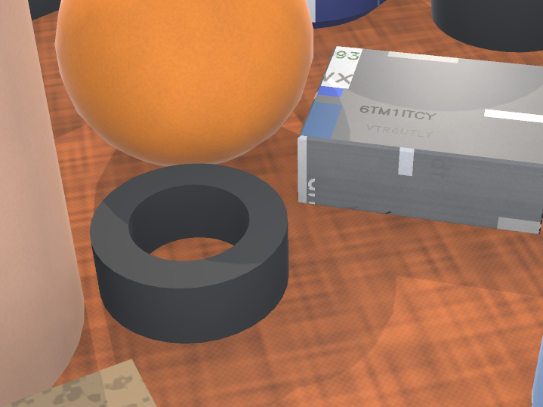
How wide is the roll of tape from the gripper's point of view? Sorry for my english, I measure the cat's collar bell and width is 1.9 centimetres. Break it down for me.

Distance ≈ 25.7 cm
Opposite edges: (93, 258), (288, 248)
Apparent size = sqrt((288 - 93)^2 + (258 - 248)^2) = 195 px
Focal length ≈ 1000 px
Physical size = distance * apparent size / focal length = 25.7 * 195 / 1000 = 5.0 cm
